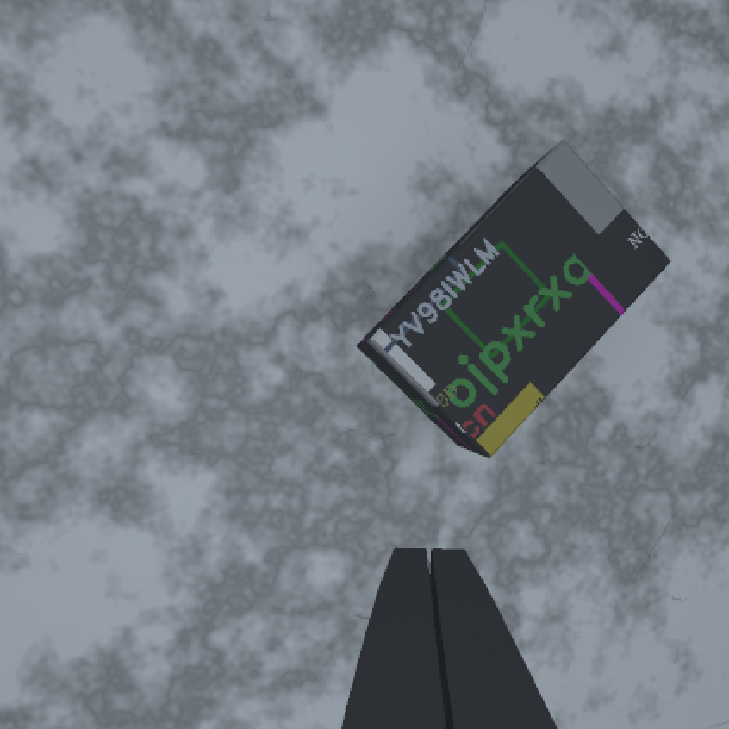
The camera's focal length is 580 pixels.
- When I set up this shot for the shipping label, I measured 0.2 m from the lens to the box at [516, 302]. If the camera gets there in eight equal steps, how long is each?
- 0.025 m.
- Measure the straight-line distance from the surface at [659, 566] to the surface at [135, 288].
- 0.251 m.
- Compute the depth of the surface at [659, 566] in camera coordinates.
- 0.251 m.
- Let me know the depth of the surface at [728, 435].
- 0.256 m.
